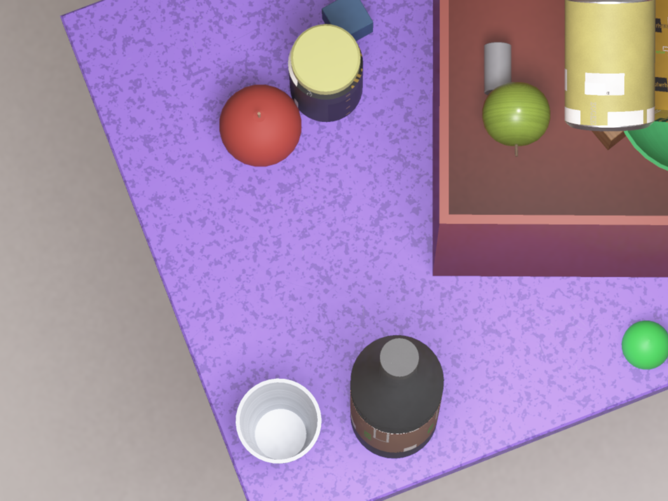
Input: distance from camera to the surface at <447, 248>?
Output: 2.61 m
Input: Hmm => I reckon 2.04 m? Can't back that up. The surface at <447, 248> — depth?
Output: 2.61 m
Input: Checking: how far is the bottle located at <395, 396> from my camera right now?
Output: 2.47 m
